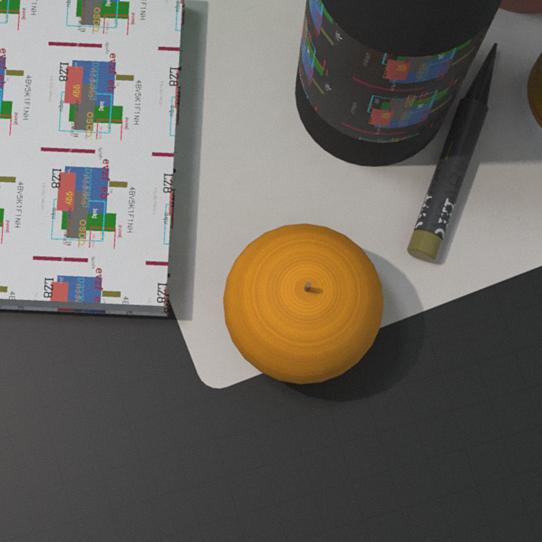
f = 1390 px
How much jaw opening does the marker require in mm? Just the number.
14
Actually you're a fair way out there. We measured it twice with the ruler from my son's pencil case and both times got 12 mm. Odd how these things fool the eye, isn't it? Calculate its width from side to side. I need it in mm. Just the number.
12
